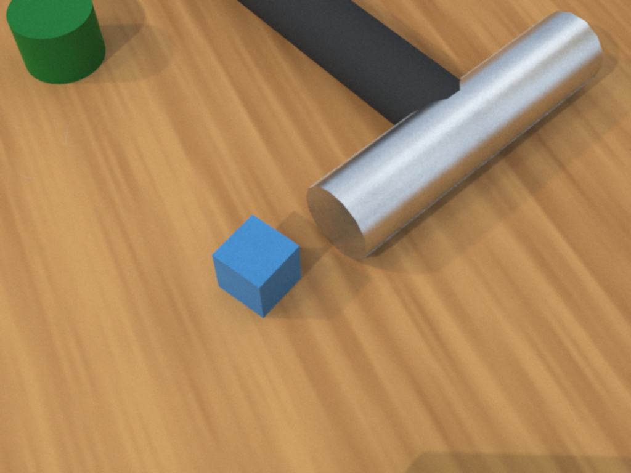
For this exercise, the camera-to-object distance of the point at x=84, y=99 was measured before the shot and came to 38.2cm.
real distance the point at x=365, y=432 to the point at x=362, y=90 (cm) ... 14.3
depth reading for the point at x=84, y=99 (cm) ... 38.2
